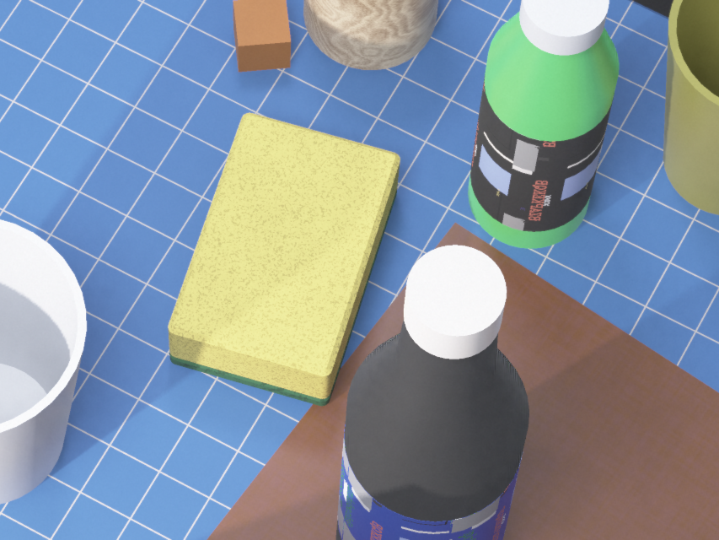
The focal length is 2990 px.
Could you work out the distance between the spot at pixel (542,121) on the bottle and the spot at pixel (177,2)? Between the spot at pixel (542,121) on the bottle and the spot at pixel (177,2), the distance is 20 cm.
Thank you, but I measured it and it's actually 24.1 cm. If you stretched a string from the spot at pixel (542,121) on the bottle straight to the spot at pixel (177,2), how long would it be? Measured point to point, the spot at pixel (542,121) on the bottle and the spot at pixel (177,2) are 24.1 cm apart.
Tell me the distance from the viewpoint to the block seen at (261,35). The block seen at (261,35) has a depth from the camera of 140.7 cm.
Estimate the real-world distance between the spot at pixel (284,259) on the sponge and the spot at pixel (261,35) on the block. The distance from the spot at pixel (284,259) on the sponge to the spot at pixel (261,35) on the block is 12.4 cm.
